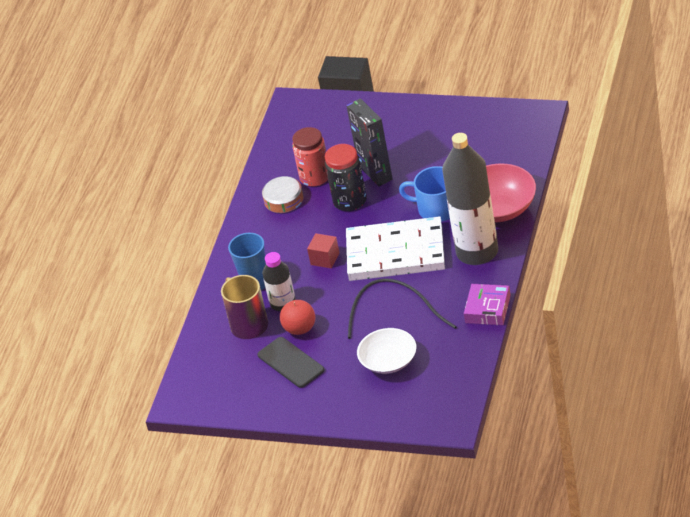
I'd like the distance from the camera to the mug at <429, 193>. About 5.48 metres.
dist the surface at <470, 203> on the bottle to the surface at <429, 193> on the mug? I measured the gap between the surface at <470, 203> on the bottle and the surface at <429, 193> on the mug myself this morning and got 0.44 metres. 0.44 metres.
